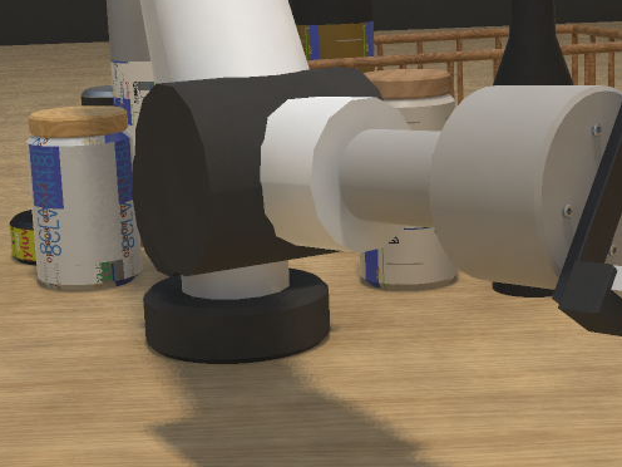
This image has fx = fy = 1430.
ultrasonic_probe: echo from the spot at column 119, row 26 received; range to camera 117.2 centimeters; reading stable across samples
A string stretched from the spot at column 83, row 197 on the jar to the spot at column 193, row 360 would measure 22.2 centimeters.
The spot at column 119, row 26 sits 117.2 centimeters from the camera.
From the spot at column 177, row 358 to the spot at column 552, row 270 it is 39.3 centimeters.
